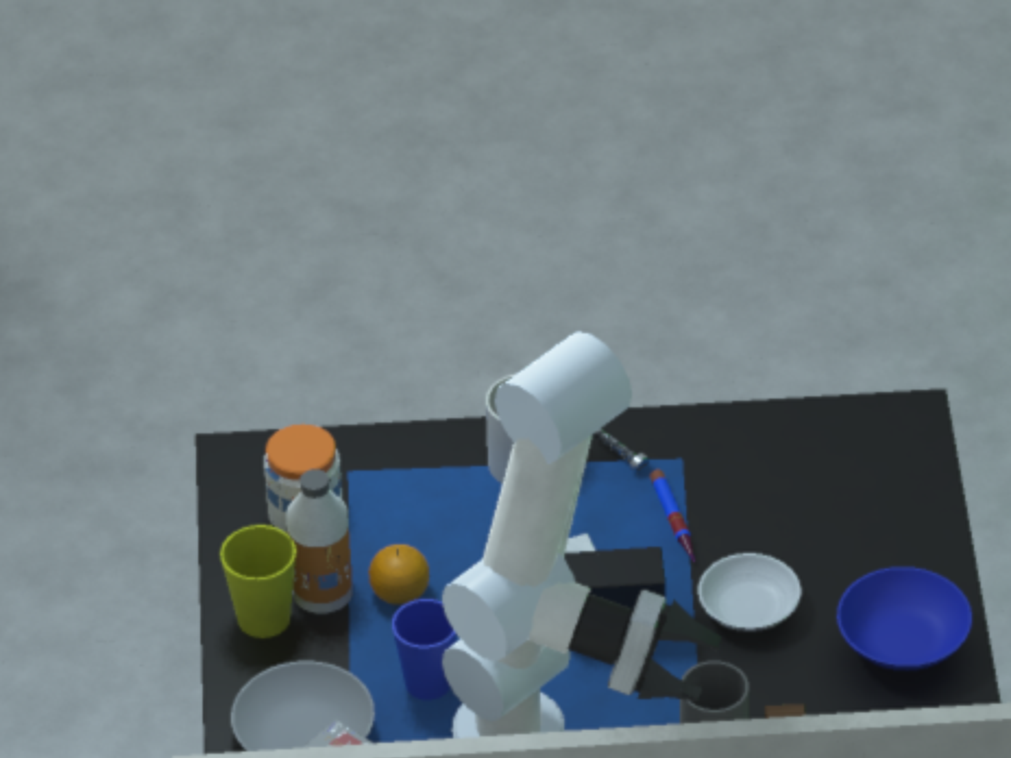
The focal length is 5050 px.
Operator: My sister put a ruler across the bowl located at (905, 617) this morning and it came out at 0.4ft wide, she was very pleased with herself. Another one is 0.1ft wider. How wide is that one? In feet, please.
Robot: 0.5ft
